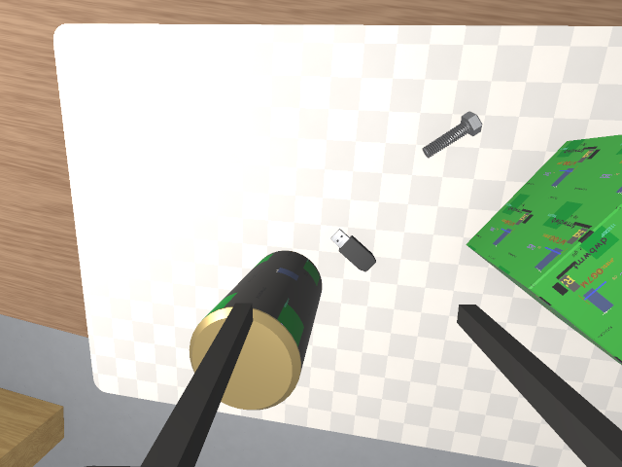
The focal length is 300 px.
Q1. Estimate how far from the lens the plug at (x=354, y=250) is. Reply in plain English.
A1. The z-distance from the camera to the plug at (x=354, y=250) is 0.259m.

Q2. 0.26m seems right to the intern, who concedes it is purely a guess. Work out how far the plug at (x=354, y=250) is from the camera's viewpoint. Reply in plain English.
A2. Measured from the camera, the plug at (x=354, y=250) is 0.259m away.

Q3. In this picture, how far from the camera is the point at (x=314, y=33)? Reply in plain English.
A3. The distance from the camera to the point at (x=314, y=33) is 0.236m.

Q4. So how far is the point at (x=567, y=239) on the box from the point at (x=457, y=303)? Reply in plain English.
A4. The direct distance between the point at (x=567, y=239) on the box and the point at (x=457, y=303) works out to 0.12m.

